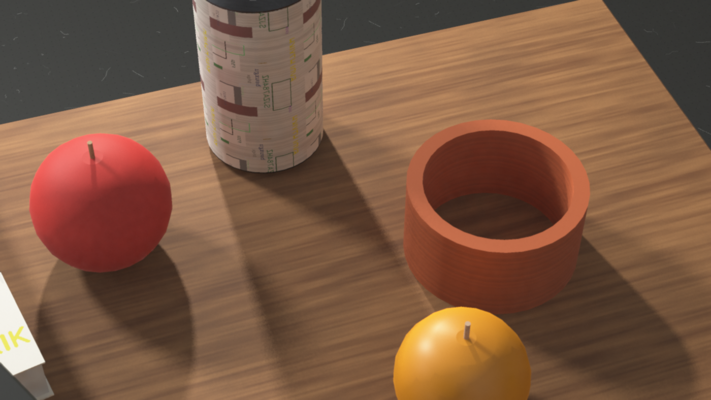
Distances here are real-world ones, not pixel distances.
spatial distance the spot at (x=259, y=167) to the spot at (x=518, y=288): 16.3 centimeters
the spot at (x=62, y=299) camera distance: 68.3 centimeters
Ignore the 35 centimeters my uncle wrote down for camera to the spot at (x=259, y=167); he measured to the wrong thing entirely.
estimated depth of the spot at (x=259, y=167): 73.5 centimeters
